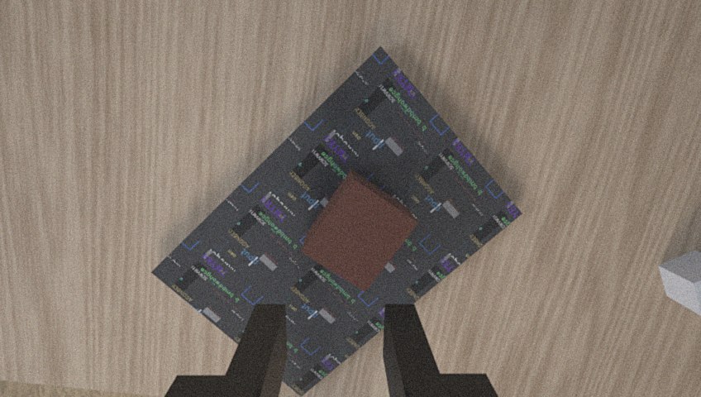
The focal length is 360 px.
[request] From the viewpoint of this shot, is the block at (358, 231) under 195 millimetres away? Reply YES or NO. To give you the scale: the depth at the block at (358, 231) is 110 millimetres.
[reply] YES
